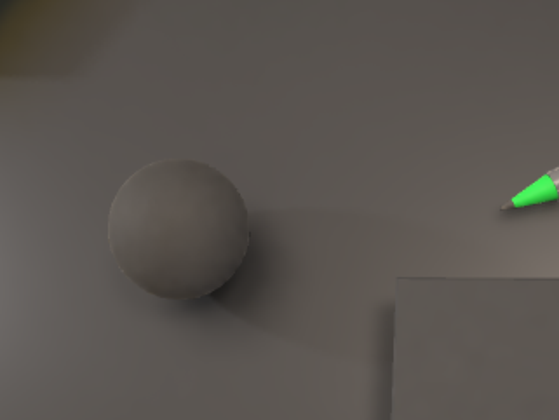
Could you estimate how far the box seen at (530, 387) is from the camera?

179 mm

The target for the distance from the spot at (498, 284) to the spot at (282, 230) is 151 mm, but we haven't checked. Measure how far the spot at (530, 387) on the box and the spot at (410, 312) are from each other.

34 mm

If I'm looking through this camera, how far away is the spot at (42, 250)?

257 mm

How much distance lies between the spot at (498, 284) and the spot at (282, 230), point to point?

73 mm

